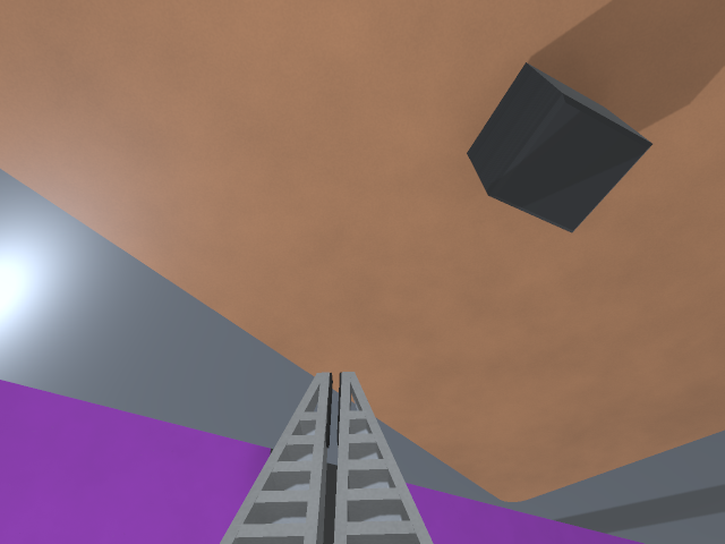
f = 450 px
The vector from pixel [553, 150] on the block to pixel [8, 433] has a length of 22in.
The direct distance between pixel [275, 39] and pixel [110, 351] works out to 7in.
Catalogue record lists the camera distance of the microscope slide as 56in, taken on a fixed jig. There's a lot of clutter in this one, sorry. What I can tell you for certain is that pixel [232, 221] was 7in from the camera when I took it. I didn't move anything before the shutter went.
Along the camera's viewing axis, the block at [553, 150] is 5in out.
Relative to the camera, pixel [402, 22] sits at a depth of 5in.
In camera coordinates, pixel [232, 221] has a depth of 7in.
